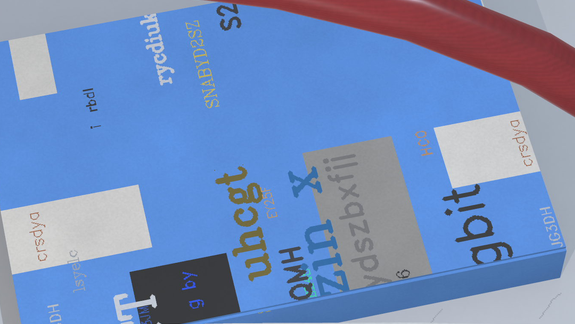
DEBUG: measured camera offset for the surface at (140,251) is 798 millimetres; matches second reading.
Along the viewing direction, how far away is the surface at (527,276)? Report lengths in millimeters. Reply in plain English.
Relative to the camera, the surface at (527,276) sits at a depth of 812 millimetres.

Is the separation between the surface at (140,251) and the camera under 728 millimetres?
nope

